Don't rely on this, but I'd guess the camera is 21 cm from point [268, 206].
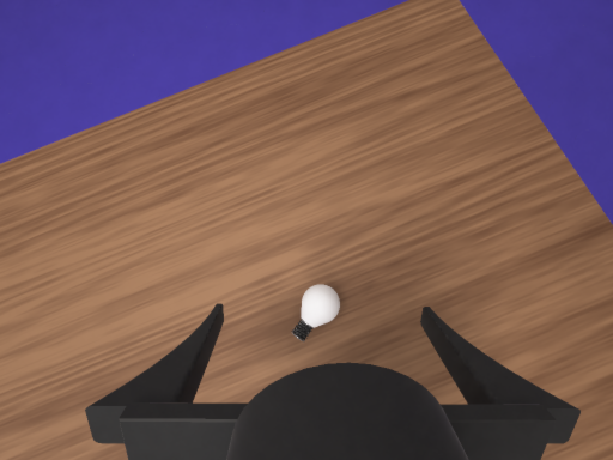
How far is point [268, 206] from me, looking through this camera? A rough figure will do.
25 cm

